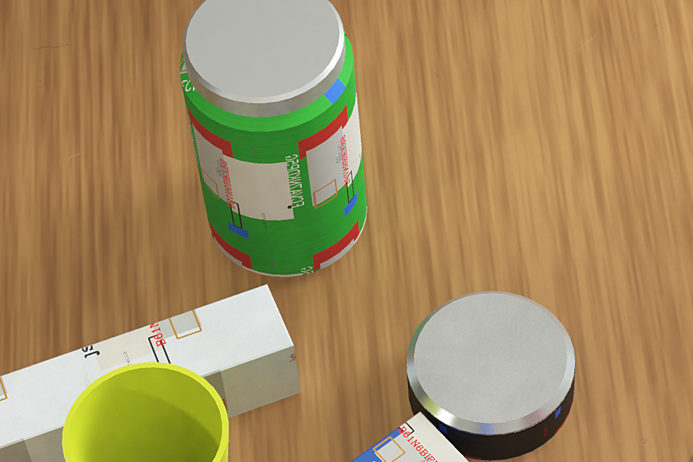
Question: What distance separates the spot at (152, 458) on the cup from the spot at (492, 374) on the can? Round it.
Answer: 7 in

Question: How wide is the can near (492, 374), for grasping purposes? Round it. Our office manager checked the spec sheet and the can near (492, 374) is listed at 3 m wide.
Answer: 3 m can't be right. It looks like about 3 in.

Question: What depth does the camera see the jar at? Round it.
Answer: 44 in

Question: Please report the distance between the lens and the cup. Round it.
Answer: 45 in

